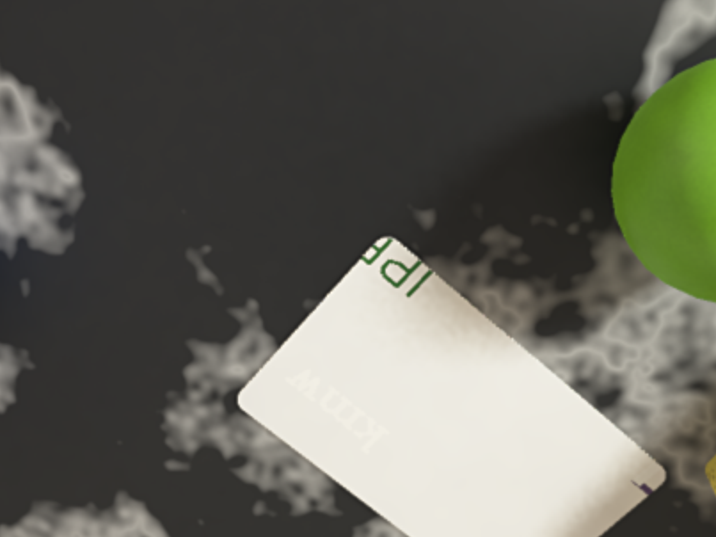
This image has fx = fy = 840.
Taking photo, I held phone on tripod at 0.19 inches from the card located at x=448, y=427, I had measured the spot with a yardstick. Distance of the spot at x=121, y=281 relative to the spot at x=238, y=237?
about 1.1 inches
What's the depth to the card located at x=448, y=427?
Roughly 7.4 inches. The 0.19 inches figure must have the wrong number or unit.
